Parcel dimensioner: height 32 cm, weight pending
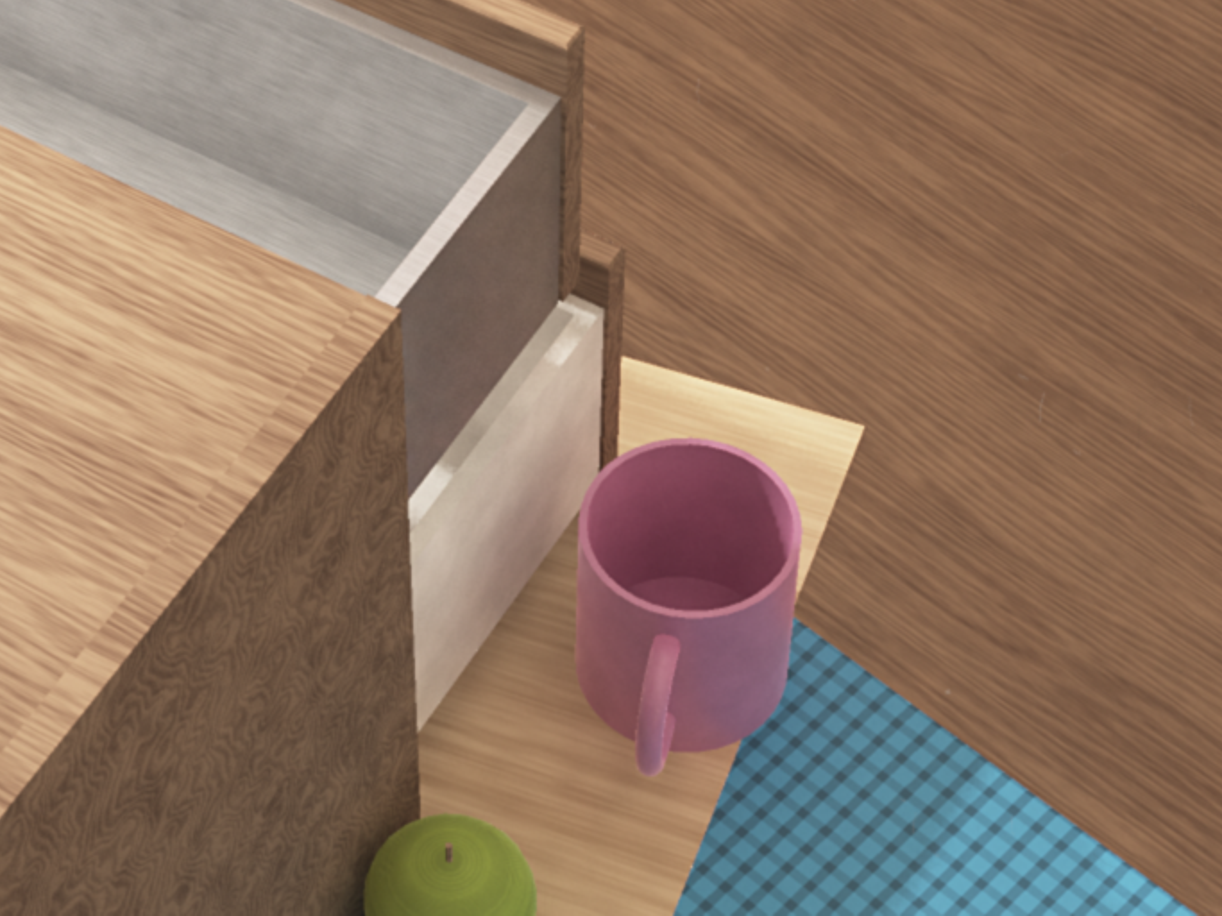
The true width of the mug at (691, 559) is 8 cm.
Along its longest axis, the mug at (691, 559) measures 12 cm.
